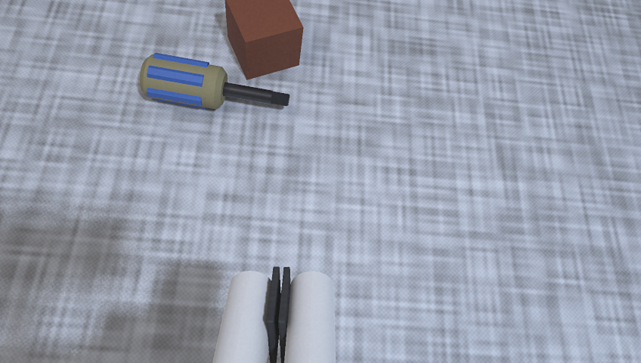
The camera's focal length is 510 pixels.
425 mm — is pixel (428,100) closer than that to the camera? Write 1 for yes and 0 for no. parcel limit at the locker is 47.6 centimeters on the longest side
1
